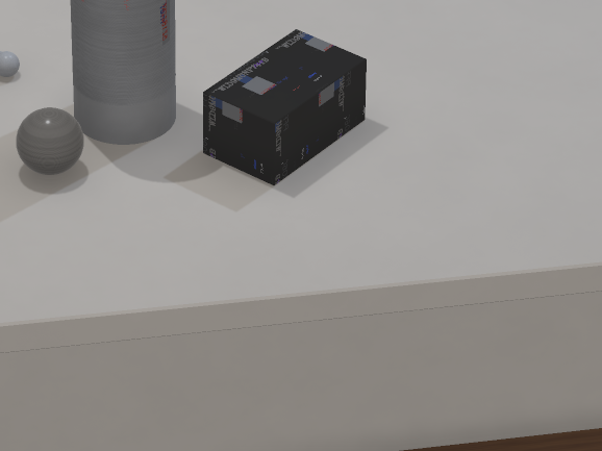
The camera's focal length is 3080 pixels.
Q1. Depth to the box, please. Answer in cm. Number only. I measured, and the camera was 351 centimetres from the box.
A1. 351

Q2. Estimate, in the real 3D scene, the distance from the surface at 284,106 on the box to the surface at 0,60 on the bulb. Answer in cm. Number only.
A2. 39

